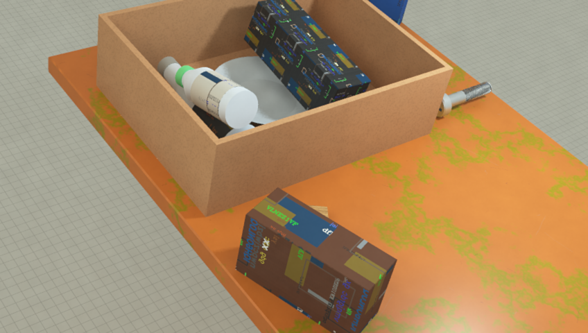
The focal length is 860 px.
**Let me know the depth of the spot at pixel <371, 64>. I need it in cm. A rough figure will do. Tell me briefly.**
About 136cm from the camera.

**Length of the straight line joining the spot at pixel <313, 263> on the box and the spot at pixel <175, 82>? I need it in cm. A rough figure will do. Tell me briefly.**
Around 40cm.

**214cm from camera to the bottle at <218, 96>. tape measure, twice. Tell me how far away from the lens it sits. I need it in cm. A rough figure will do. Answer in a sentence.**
The stated value is 214cm.

